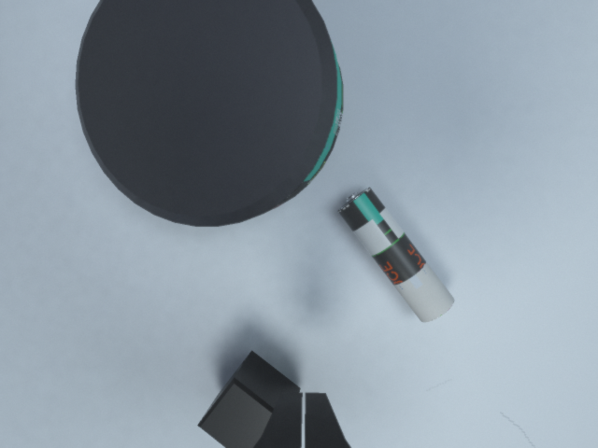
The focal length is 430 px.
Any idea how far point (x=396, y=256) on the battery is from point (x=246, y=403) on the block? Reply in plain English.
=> About 7.4 centimetres.
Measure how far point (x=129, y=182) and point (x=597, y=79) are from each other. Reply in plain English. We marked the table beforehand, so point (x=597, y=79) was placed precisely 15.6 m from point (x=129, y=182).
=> Roughly 15.6 centimetres. The 15.6 m figure must have the wrong number or unit.
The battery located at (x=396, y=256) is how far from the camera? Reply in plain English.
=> 14.6 centimetres or so.
